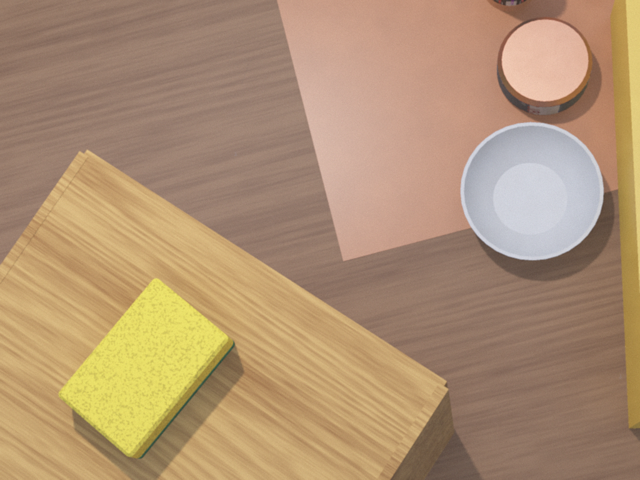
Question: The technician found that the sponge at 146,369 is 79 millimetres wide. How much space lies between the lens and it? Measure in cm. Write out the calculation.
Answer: Actual size ≈ 7.9 cm (as stated)
Edge pixels: (105, 336), (186, 403)
Apparent size = √((186 - 105)² + (403 - 336)²) = 105 px
Focal length ≈ 1410 px
Depth = focal length × actual size / apparent size = 1410 × 7.9 / 105 = 106.1 cm
